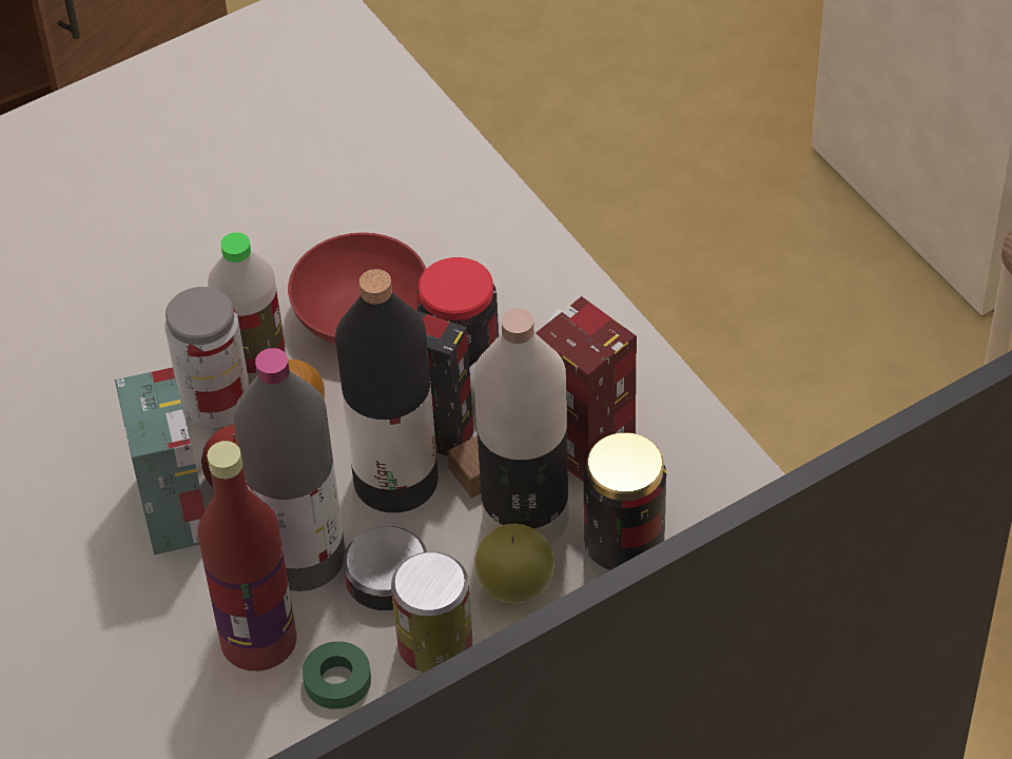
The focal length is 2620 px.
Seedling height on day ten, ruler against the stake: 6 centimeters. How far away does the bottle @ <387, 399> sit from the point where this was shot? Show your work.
True size: about 8.5 cm
Edge pixels: (343, 396), (430, 385)
Size in the image = sqrt((430 - 343)^2 + (396 - 385)^2) = 88 px
Distance from the camera = focal length * true size / size in the image = 2620 * 8.5 / 88 = 253.1 cm
